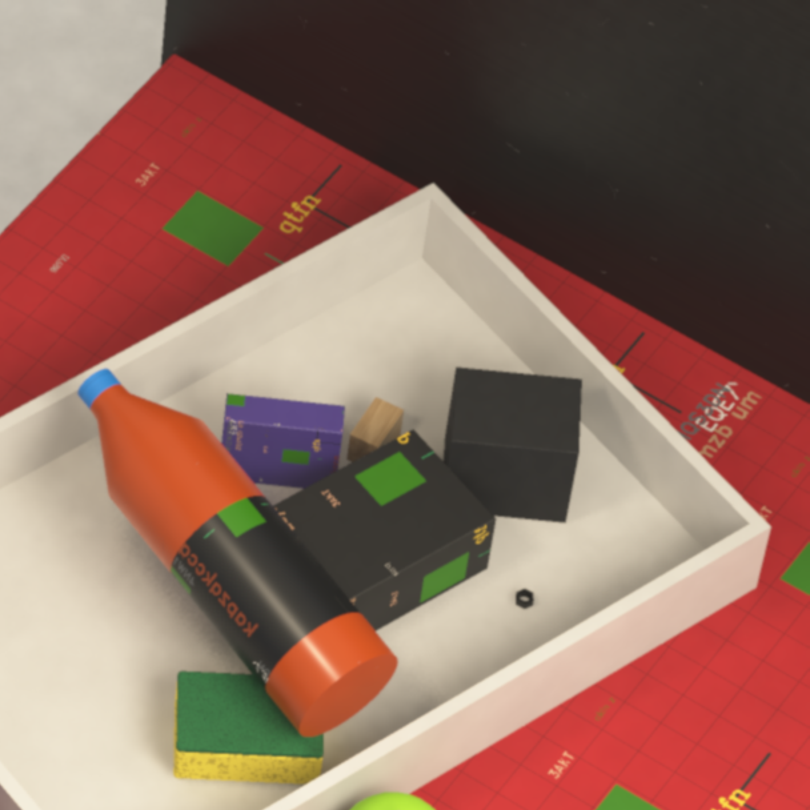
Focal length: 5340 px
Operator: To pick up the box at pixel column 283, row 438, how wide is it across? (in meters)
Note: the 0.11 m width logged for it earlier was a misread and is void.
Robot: 0.09
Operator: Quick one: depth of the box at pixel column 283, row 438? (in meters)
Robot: 3.98
